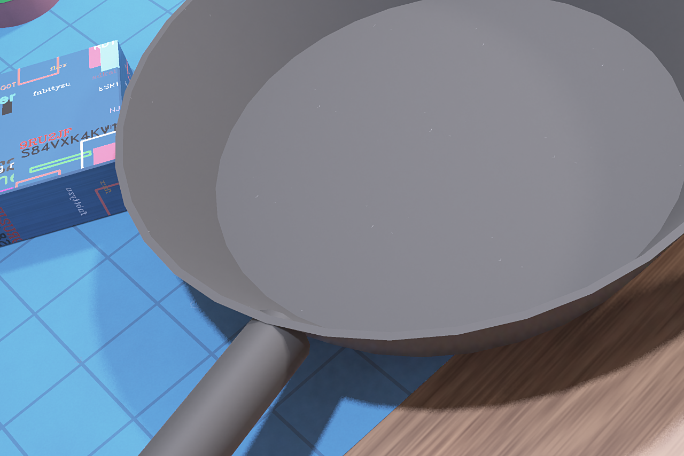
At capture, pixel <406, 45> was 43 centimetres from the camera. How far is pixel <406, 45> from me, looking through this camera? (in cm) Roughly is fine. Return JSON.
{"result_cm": 43}
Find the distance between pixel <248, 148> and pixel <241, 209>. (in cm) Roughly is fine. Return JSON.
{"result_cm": 3}
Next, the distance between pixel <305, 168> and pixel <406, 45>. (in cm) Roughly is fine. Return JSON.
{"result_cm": 7}
